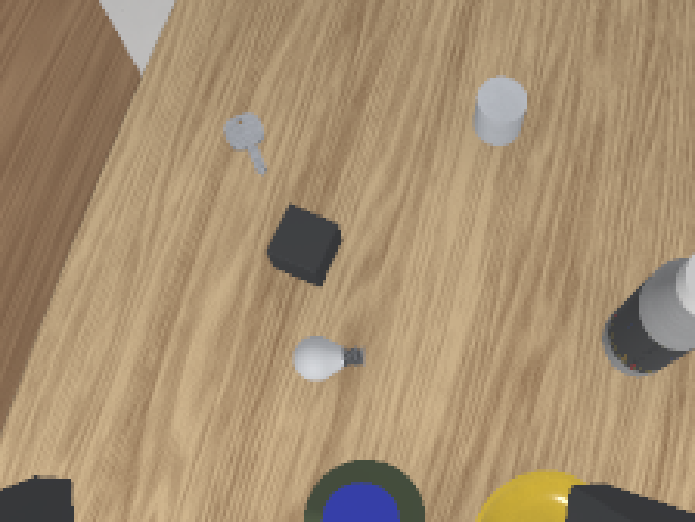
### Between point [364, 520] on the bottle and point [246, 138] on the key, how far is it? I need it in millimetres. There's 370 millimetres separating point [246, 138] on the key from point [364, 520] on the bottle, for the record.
370 millimetres.

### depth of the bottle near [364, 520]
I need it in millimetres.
Approx. 403 millimetres.

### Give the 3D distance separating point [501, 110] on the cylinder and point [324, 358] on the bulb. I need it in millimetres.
Approx. 235 millimetres.

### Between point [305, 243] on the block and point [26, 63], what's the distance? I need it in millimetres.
Approx. 744 millimetres.

